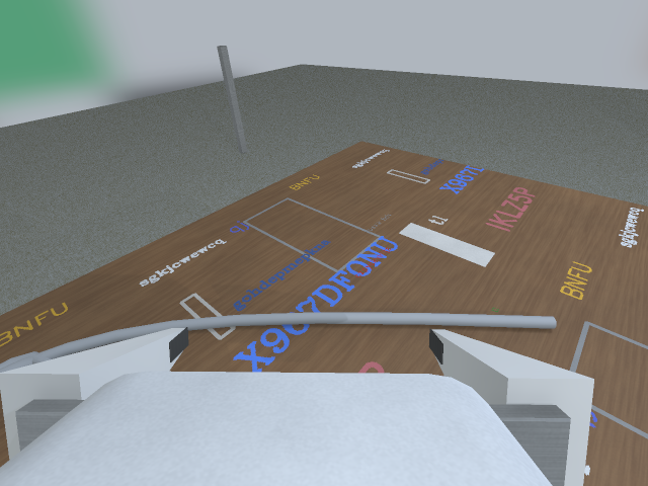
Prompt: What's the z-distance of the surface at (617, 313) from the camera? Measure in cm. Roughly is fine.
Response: 19cm.

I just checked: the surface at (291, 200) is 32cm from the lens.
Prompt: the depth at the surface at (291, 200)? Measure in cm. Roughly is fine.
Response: 32cm.

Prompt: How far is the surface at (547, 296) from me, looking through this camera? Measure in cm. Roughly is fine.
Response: 20cm.

